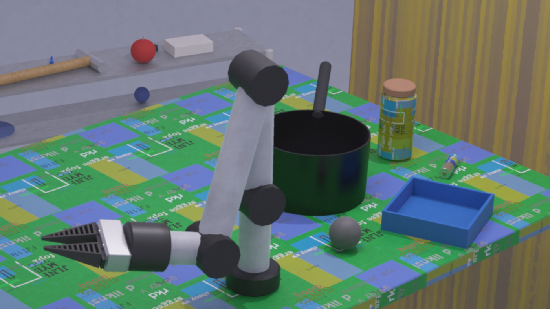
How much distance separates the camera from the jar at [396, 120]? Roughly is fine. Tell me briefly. It's roughly 10 ft from the lens.
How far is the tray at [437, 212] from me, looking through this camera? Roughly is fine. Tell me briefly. I'd say 10 ft.
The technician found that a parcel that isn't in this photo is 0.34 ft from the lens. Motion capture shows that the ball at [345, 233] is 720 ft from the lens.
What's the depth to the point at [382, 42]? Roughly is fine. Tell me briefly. Around 12 ft.
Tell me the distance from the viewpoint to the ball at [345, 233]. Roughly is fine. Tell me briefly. 720 ft can't be right. It looks like about 9 ft.
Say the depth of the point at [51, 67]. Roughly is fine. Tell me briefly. Its depth is about 13 ft.
